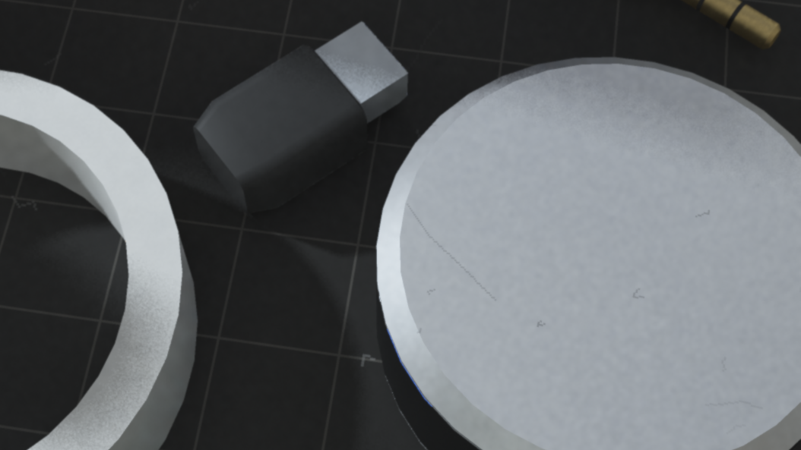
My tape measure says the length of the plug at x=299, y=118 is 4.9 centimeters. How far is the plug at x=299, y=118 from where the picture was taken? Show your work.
True span = 4.9 cm (from the question)
Edges: (214, 174), (393, 57)
Span in the image = √((393 - 214)² + (174 - 57)²) = 214 px
Focal length ≈ 1370 px
Depth = focal length × true span / span in the image = 1370 × 4.9 / 214 = 31.4 cm
